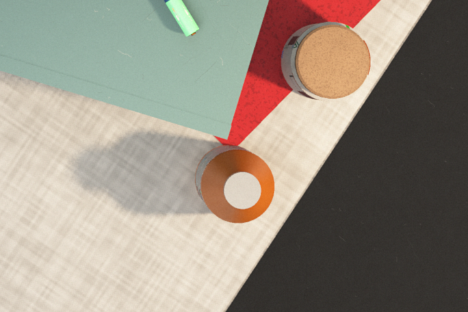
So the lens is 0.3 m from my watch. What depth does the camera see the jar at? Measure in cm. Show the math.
True size ≈ 6.6 cm
Edges: (325, 22), (325, 101)
Apparent size = 101 − 22 = 79 px
Focal length ≈ 2450 px
Distance = focal length × true size ÷ apparent size = 2450 × 6.6 ÷ 79 = 204.7 cm
